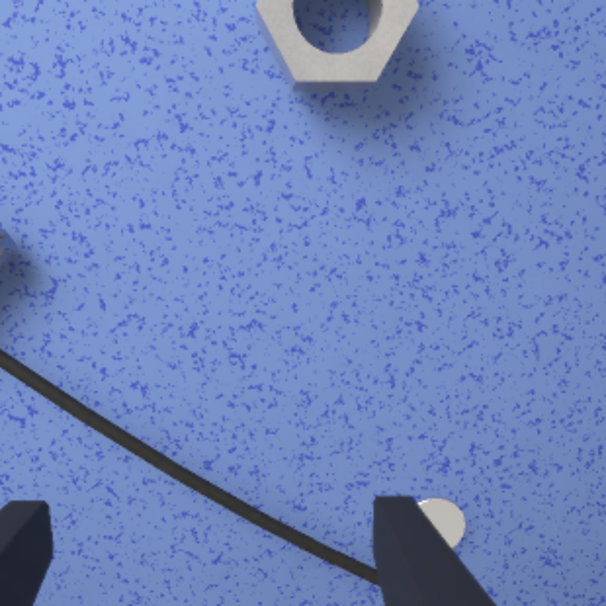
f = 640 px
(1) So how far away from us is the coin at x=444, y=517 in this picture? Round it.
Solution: 19 cm
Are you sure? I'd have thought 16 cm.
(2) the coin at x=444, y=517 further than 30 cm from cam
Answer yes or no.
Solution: no
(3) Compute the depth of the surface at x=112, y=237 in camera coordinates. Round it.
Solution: 17 cm
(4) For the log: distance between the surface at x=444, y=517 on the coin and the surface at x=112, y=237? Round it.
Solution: 13 cm
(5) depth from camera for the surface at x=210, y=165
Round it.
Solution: 17 cm
